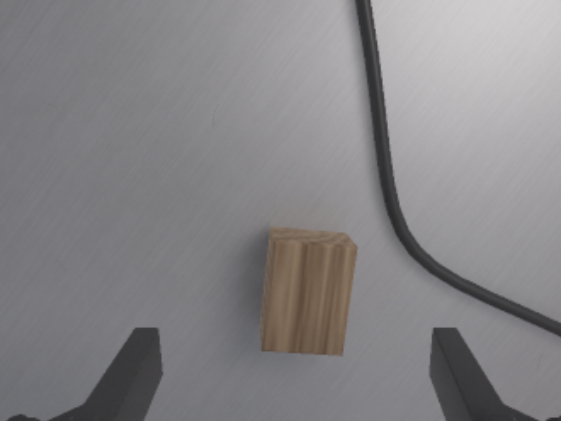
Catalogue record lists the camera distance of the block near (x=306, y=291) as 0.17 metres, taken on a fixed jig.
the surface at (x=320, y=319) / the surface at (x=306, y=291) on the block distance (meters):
0.01
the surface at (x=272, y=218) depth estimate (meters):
0.19
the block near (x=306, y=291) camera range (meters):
0.17
